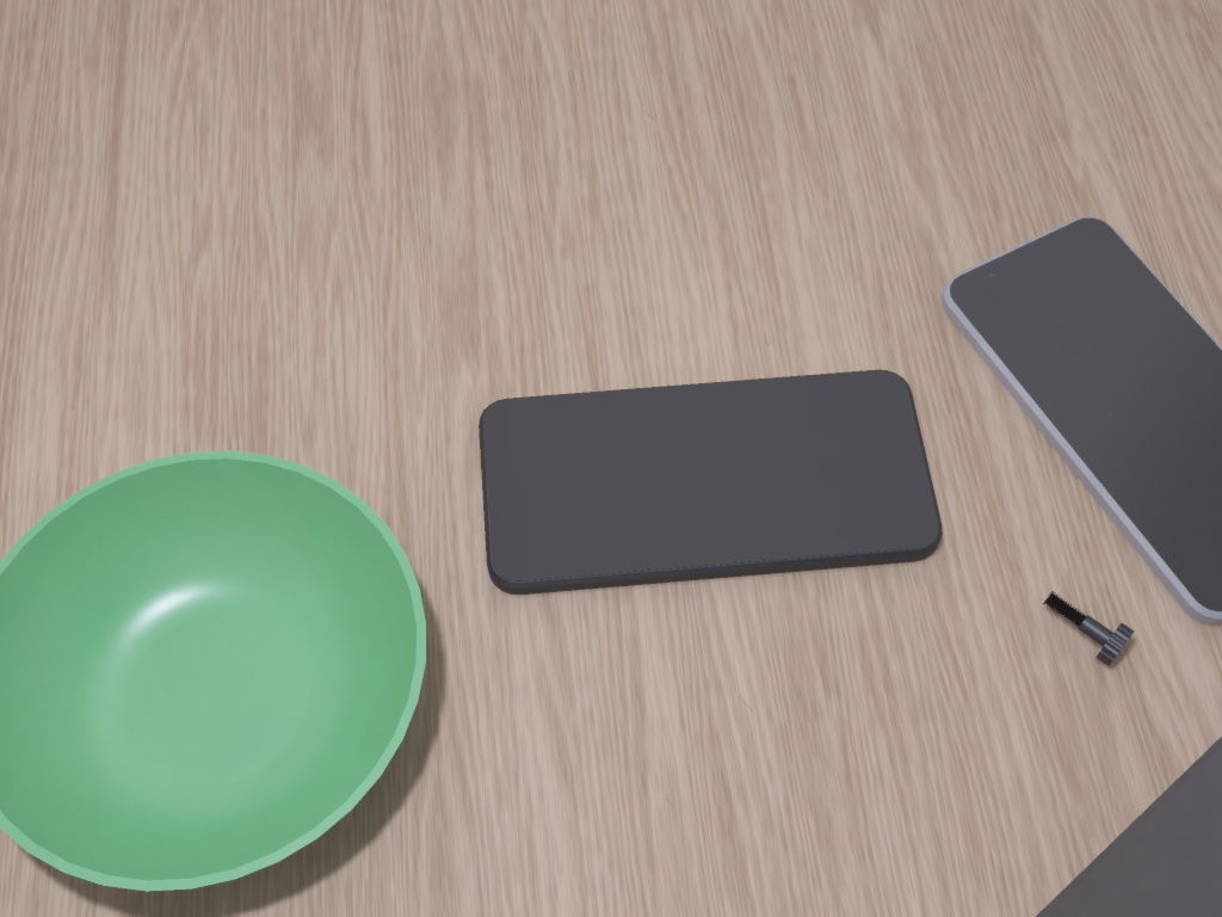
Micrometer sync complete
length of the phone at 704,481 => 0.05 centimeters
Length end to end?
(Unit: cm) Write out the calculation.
0.05 centimeters can't be right, so I'll go by the picture.
Distance from the camera ≈ 53.1 cm
Edge pixels: (484, 499), (927, 463)
Size in the image = √((927 − 484)² + (499 − 463)²) = 444 px
Focal length ≈ 1520 px
Physical size = distance from the camera × size in the image ÷ focal length = 53.1 × 444 ÷ 1520 = 15.5 cm
